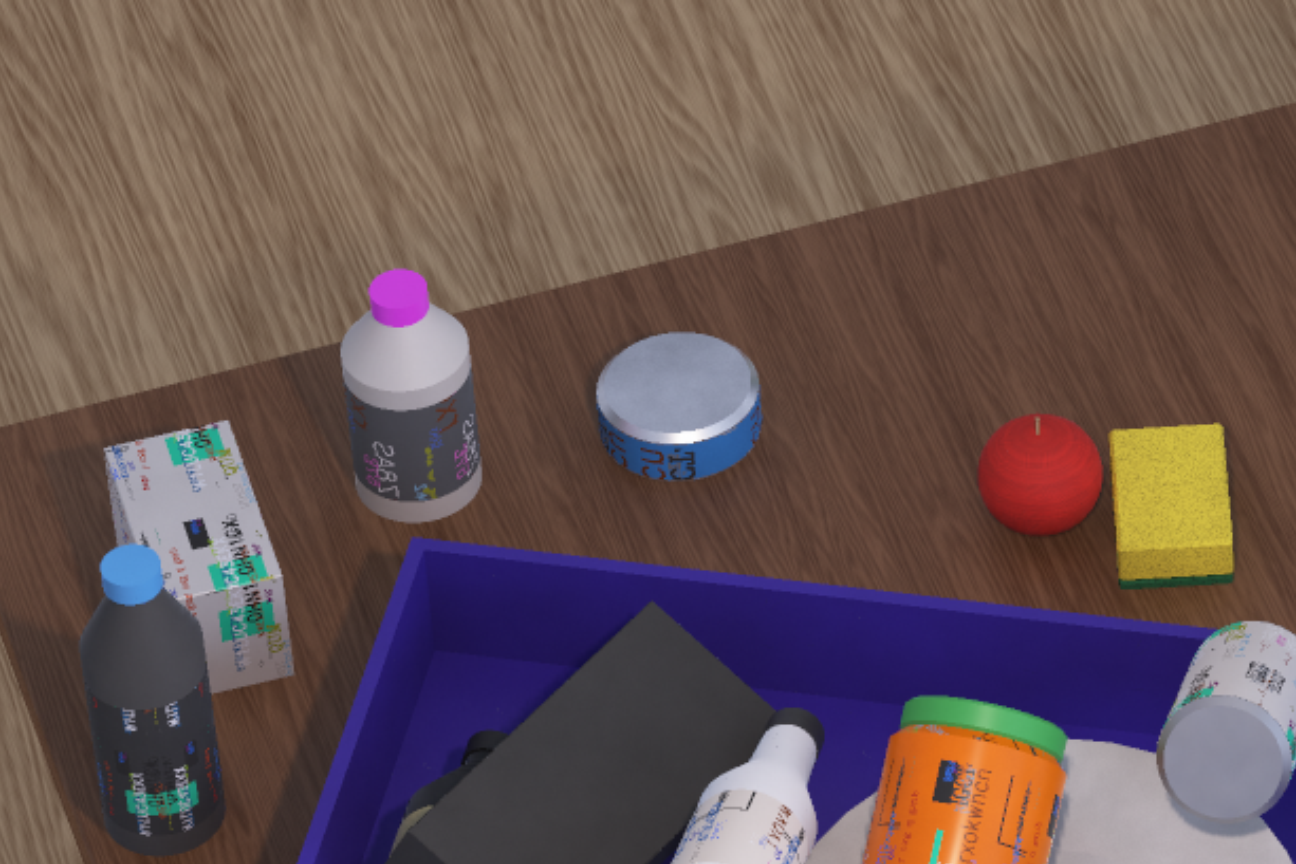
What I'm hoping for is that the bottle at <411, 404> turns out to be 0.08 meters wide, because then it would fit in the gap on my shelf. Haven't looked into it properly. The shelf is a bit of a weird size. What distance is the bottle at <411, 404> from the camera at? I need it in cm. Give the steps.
True size ≈ 6.4 cm
Edge pixels: (347, 402), (471, 389)
Size in the image = √((471 − 347)² + (402 − 389)²) = 125 px
Focal length ≈ 10020 px
Depth = focal length × true size ÷ size in the image = 10020 × 6.4 ÷ 125 = 513.0 cm
